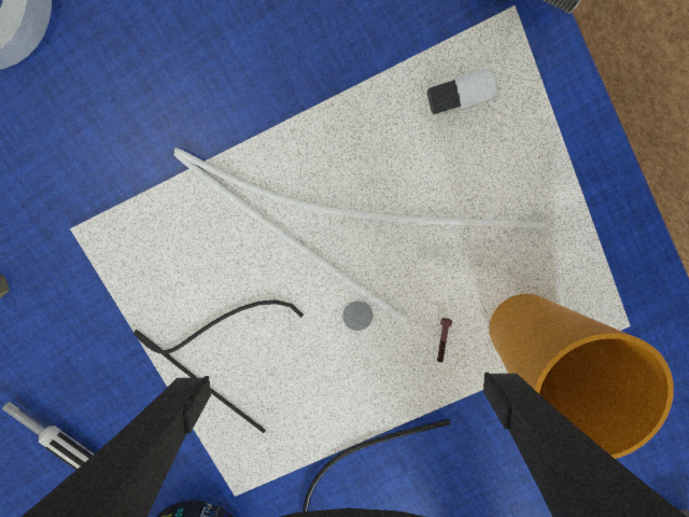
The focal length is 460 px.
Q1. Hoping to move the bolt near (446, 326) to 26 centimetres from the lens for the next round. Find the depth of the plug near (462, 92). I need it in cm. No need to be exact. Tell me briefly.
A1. Maybe 30 centimetres.

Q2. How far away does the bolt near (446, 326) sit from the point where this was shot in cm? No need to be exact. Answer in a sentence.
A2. I'd say 35 centimetres.

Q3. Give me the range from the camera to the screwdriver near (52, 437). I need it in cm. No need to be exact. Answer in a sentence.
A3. I'd estimate 36 centimetres.

